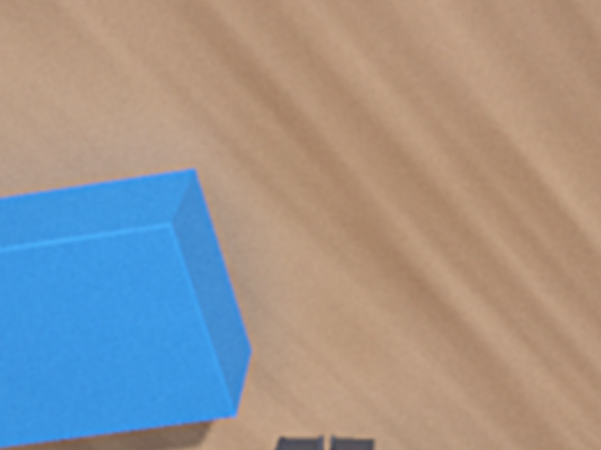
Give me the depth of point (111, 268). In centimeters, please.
11.1
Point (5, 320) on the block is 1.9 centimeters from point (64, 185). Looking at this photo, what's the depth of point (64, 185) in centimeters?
12.6
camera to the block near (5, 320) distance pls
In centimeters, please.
11.8
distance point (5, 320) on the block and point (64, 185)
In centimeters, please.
1.9
